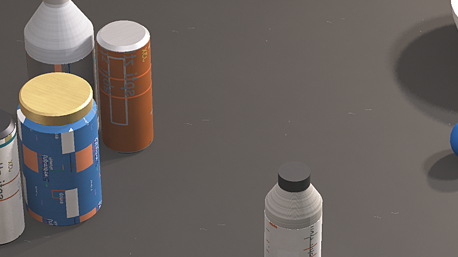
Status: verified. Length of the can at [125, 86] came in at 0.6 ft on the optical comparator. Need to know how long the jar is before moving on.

0.7 ft.

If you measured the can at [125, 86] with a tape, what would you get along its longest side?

0.6 ft.

